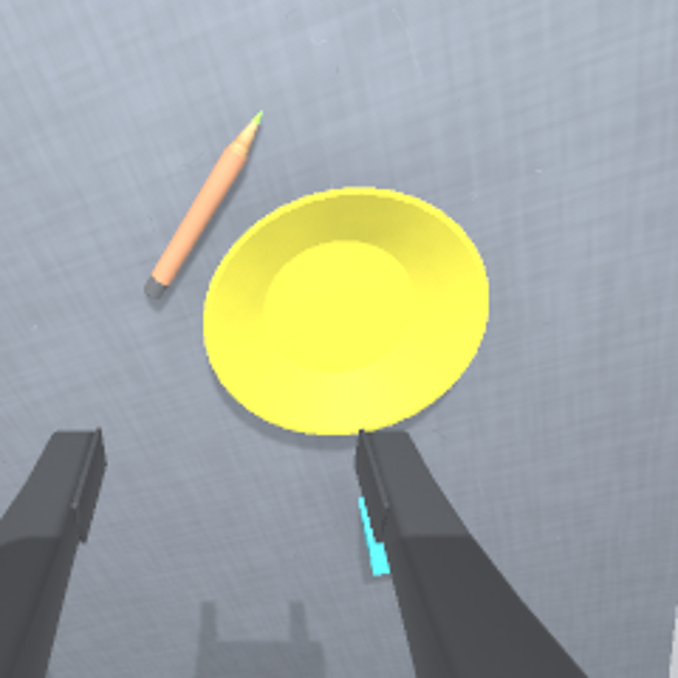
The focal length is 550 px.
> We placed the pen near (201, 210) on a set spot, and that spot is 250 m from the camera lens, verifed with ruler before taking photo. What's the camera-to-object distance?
It looks closer to 250 millimetres, so I'd double-check that 250 m.
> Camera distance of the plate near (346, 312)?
300 millimetres
